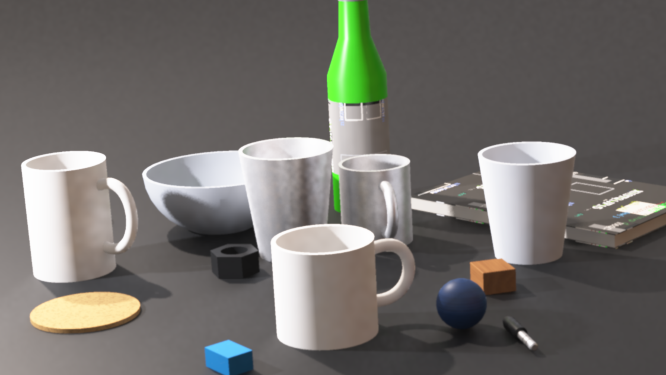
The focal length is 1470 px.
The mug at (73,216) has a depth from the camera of 131 cm.
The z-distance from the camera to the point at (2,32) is 291 cm.
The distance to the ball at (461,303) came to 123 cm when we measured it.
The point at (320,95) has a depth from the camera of 229 cm.
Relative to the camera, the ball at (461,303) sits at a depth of 123 cm.
